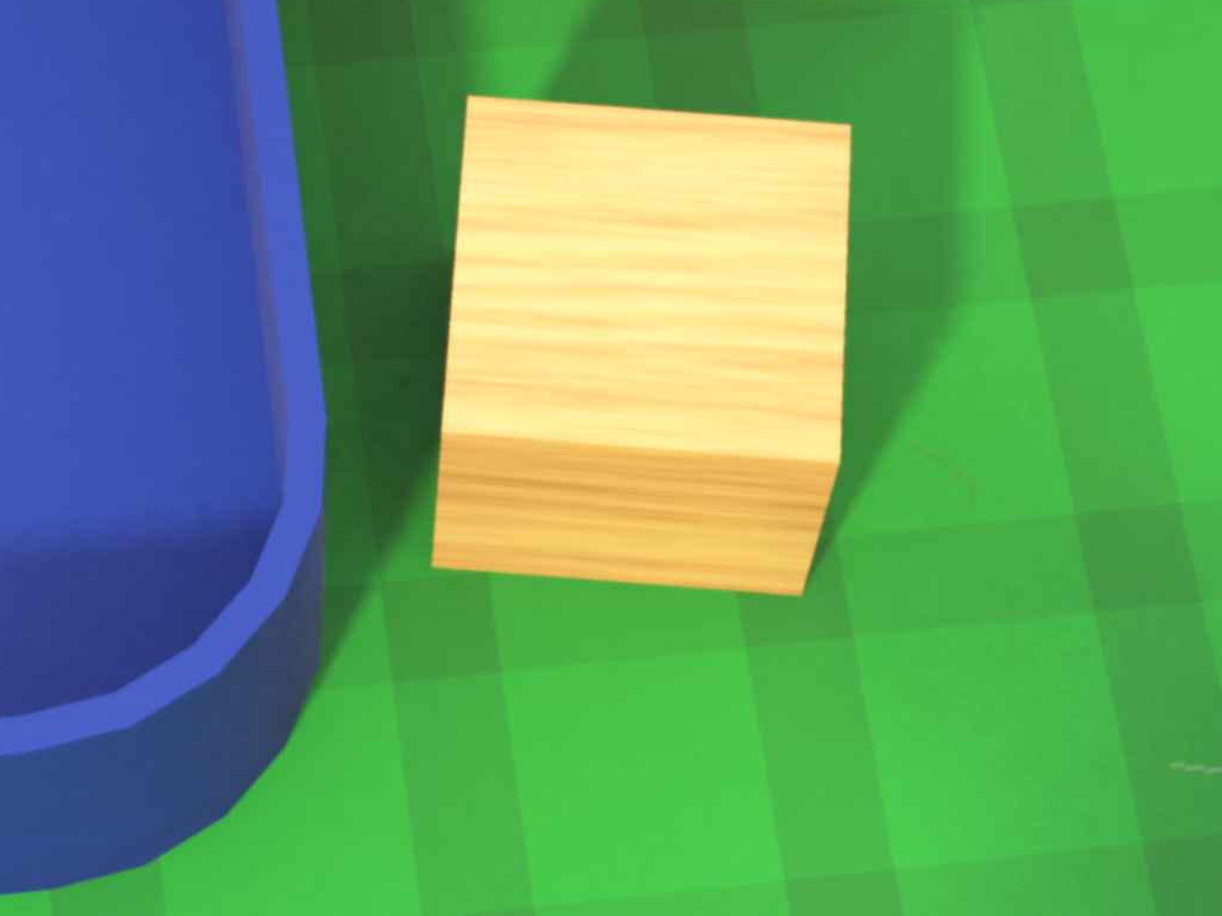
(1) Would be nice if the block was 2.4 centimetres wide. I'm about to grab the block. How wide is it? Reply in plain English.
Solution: My estimate is 4.7 centimetres.
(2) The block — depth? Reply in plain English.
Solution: Somewhere near 48.3 centimetres.
